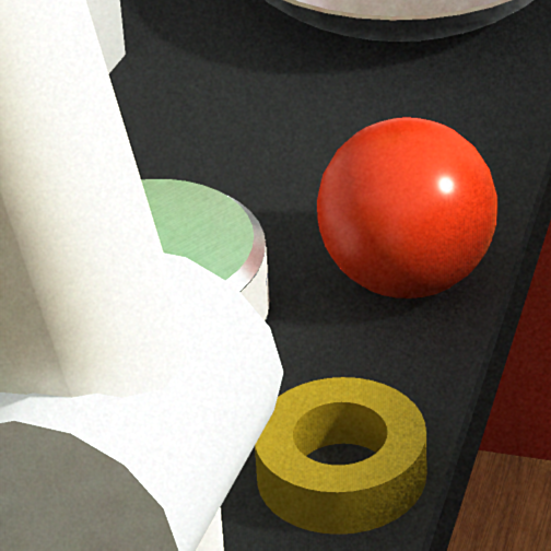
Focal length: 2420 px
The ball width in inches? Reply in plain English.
Probably around 2.6 inches.
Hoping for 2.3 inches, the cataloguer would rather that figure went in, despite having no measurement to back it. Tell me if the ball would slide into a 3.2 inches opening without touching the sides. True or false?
true
